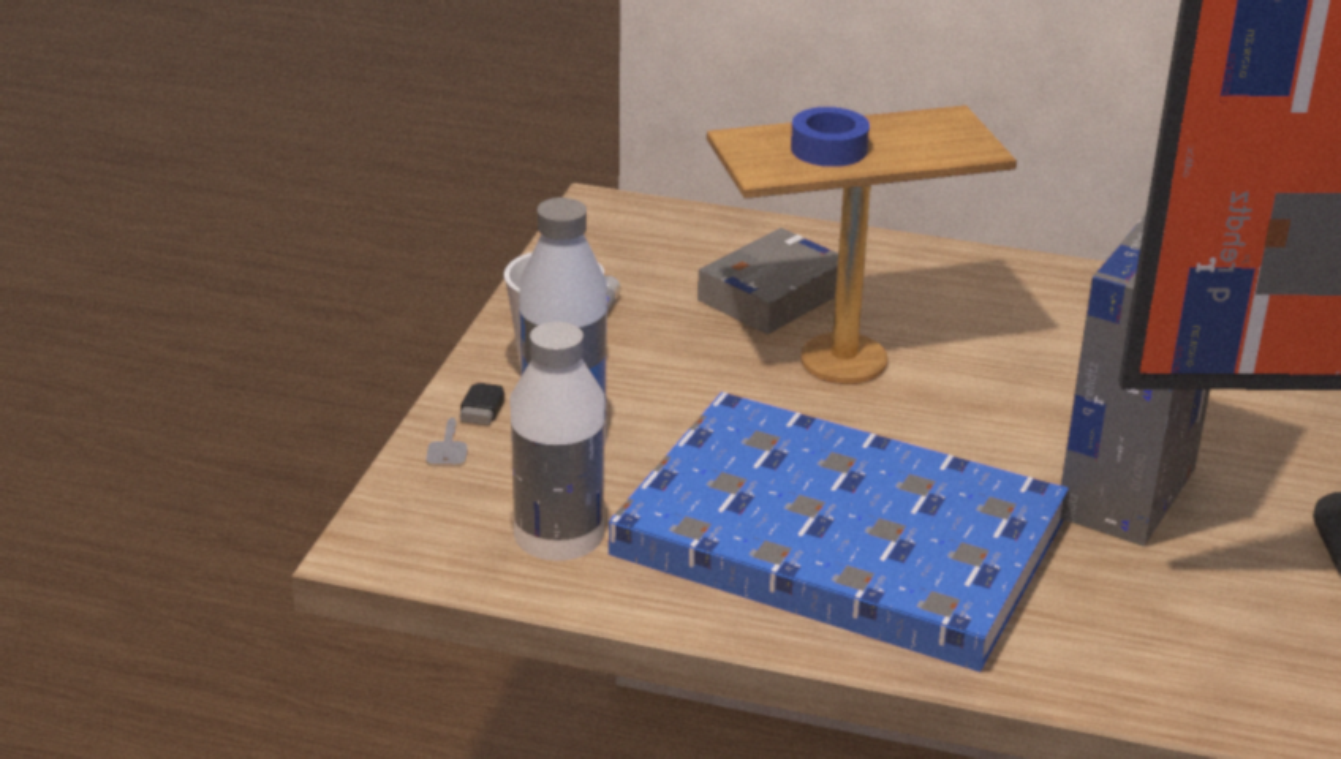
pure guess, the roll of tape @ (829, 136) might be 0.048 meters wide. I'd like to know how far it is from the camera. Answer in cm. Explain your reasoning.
Physical span ≈ 4.8 cm
Endpoints: (791, 136), (867, 136)
Span in the image = 867 - 791 = 76 px
Focal length ≈ 2030 px
Distance from the camera = focal length × physical span / span in the image = 2030 × 4.8 / 76 = 128.2 cm
